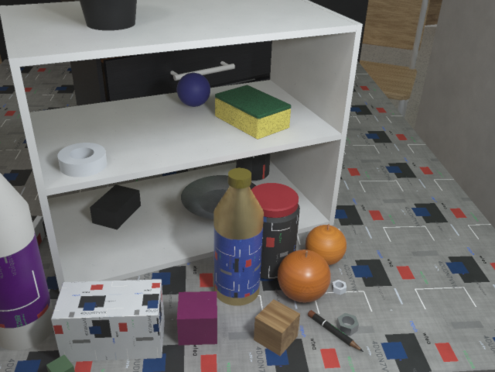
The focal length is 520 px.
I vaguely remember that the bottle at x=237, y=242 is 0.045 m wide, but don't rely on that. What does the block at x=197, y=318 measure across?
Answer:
0.049 m
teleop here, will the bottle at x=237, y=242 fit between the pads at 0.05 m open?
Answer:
No
